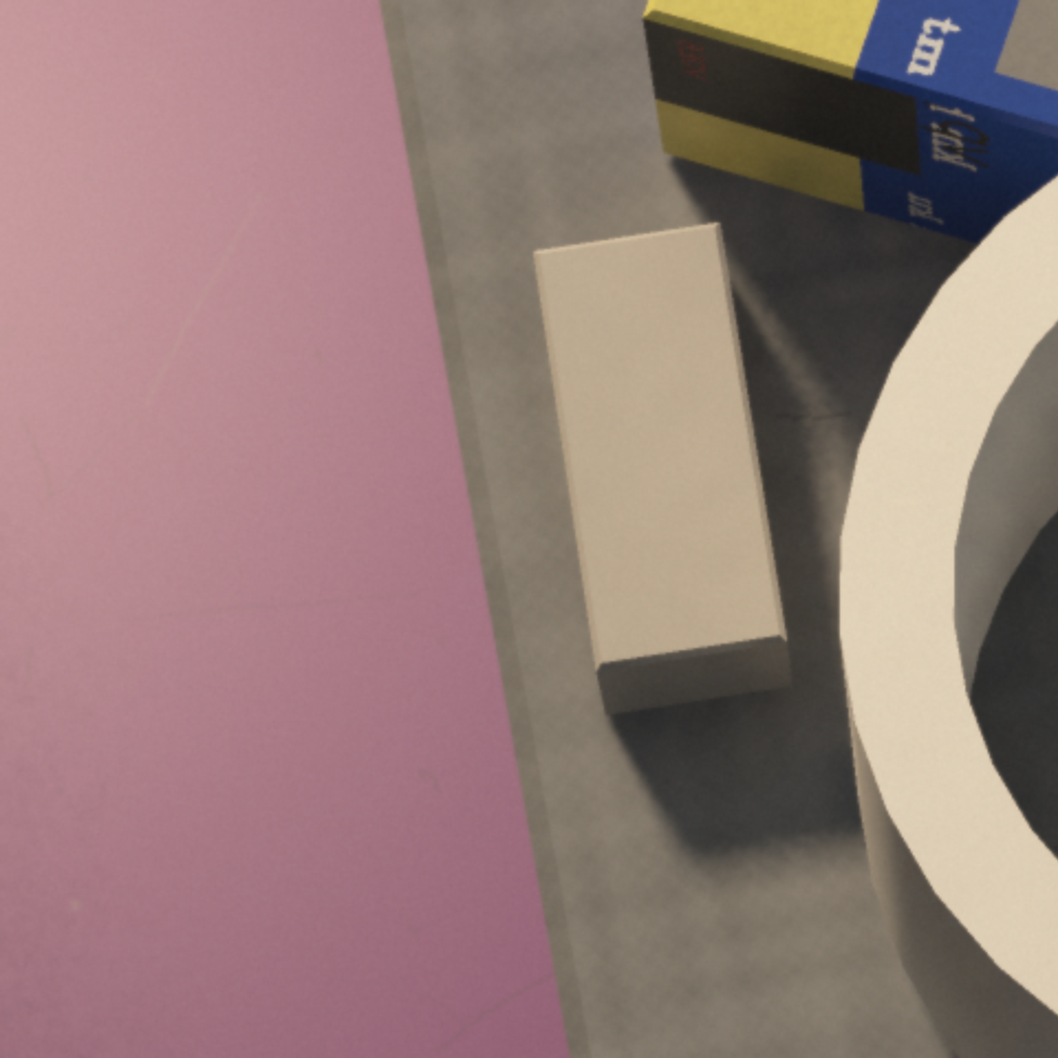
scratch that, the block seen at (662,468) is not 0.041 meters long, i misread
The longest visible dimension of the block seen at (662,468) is 0.043 meters.
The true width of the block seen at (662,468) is 0.017 meters.
